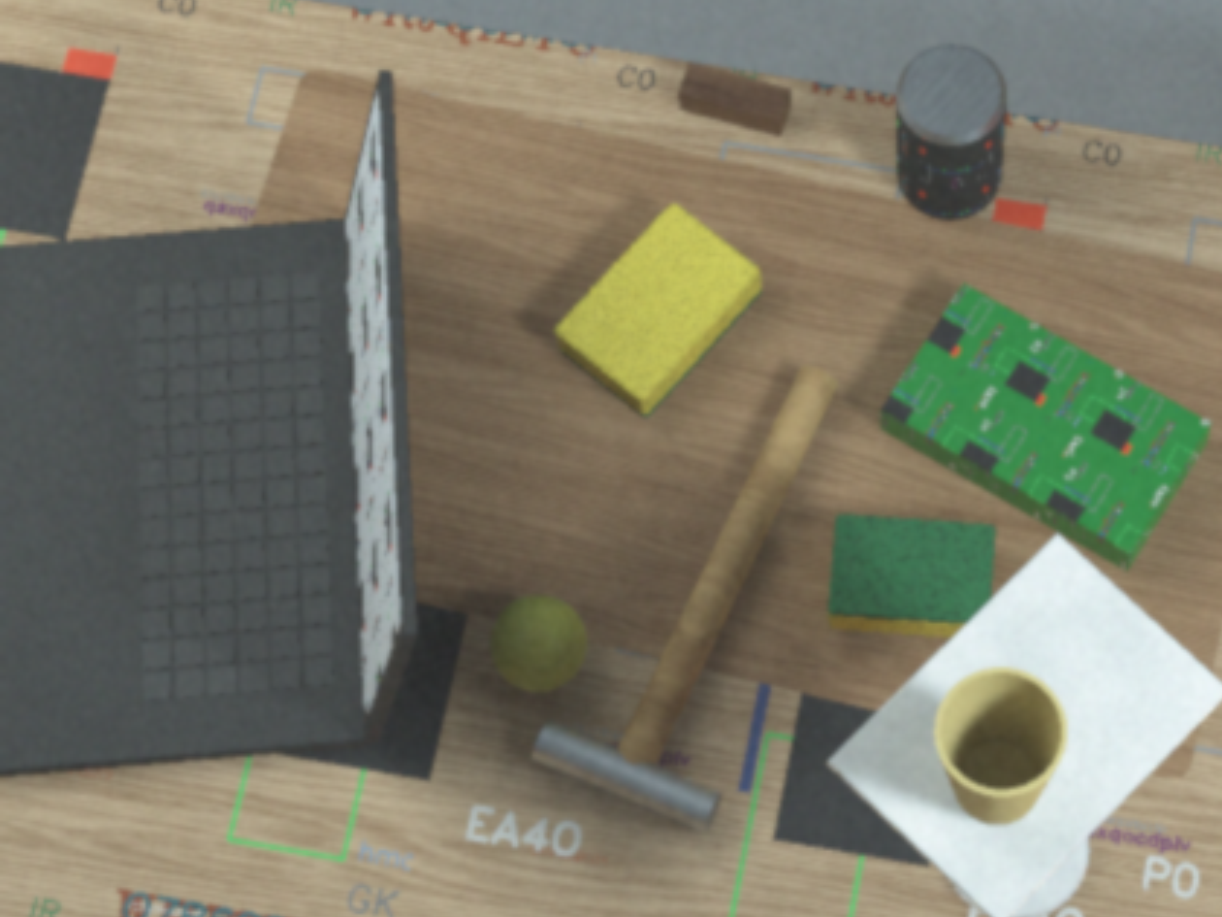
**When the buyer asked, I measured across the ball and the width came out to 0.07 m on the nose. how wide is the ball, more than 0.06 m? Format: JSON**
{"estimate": true}

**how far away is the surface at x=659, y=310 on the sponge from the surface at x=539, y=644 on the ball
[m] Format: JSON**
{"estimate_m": 0.29}

